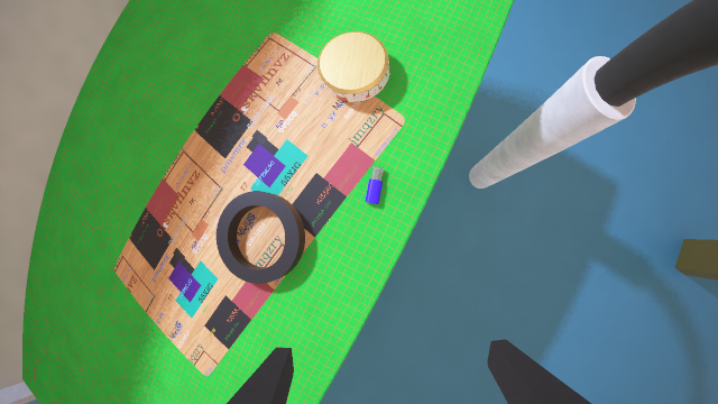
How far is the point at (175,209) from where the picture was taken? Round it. 17 inches
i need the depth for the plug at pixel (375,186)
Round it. 15 inches
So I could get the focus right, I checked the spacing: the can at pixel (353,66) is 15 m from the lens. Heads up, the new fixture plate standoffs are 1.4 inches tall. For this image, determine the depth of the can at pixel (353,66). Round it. It looks closer to 15 inches, so I'd double-check that 15 m.
